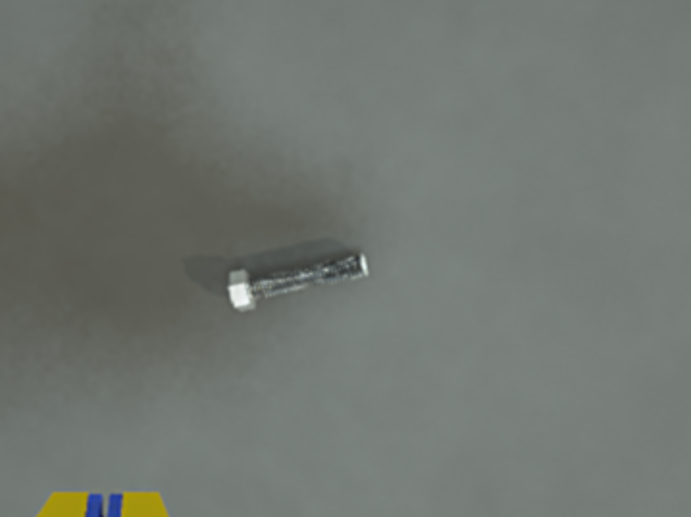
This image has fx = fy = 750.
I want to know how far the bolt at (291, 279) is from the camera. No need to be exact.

~26 centimetres.

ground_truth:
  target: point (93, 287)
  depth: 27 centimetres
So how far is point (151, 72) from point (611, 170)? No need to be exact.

~15 centimetres.

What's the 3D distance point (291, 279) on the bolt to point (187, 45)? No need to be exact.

~9 centimetres.

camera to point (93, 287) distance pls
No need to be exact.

27 centimetres.

